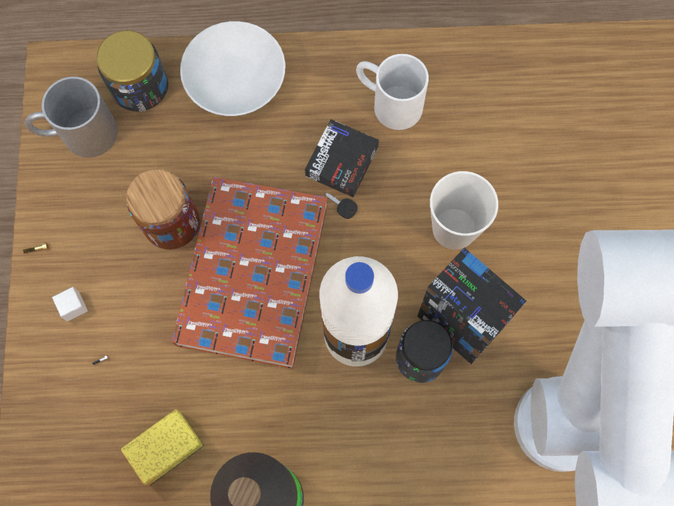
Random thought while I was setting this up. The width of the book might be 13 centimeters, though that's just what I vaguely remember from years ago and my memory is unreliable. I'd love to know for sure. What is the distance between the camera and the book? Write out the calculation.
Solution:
Actual span ≈ 16.6 cm
Opposite edges: (192, 259), (310, 284)
Span in the image = √((310 − 192)² + (284 − 259)²) = 121 px
Focal length ≈ 880 px
Depth = focal length × actual span ÷ span in the image = 880 × 16.6 ÷ 121 = 120.7 cm
